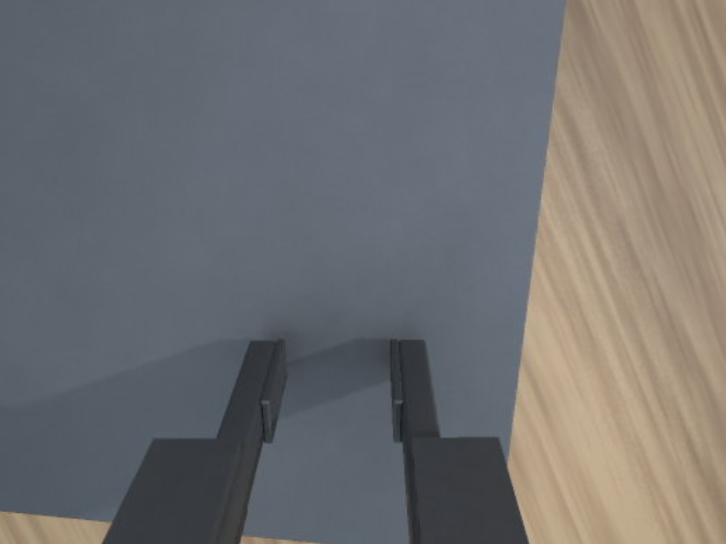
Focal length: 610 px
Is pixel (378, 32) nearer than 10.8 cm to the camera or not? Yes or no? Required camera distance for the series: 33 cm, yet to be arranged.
No
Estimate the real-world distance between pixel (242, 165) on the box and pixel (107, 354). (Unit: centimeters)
6.8 cm
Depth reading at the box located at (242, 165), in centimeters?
16.9 cm
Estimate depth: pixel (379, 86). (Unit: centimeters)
16.4 cm
